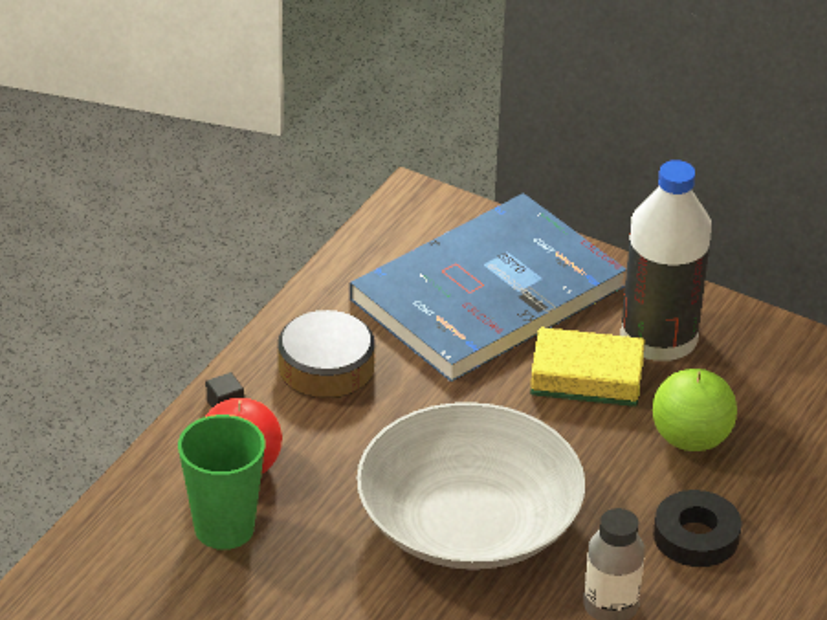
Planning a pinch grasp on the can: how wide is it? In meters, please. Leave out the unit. 0.08
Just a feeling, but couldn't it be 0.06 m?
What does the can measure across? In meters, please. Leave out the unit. 0.08
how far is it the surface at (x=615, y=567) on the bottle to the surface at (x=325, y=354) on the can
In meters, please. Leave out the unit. 0.37
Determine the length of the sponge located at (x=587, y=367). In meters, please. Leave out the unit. 0.09
